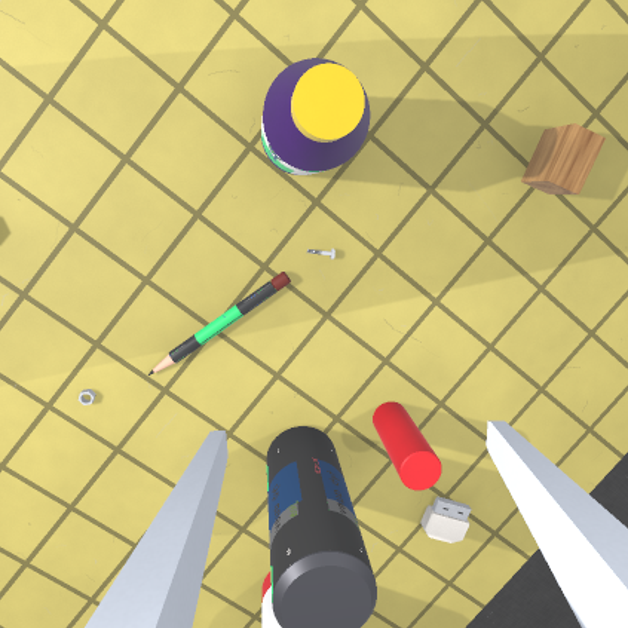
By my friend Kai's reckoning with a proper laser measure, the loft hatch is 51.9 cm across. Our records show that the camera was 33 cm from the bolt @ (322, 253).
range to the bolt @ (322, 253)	33 cm
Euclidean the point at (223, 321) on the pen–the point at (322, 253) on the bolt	8.4 cm
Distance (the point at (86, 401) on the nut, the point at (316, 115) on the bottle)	26.3 cm
